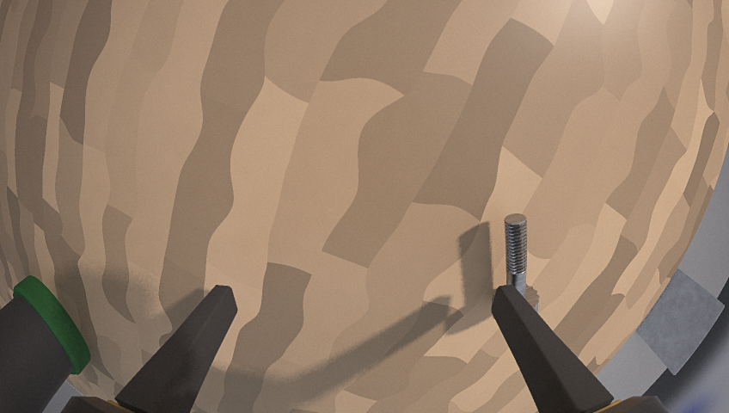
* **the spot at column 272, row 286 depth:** 107 mm
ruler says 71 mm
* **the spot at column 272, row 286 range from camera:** 71 mm
